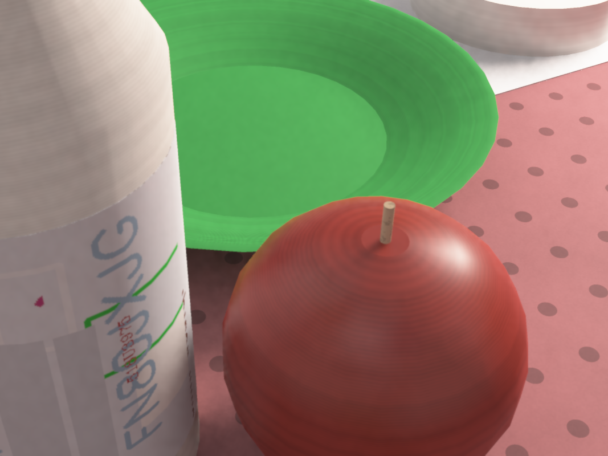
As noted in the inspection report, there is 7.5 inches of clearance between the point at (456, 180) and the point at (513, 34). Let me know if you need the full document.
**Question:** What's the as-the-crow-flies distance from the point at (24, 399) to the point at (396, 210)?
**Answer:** Around 5.1 inches

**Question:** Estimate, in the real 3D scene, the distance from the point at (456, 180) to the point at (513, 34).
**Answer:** 7.5 inches

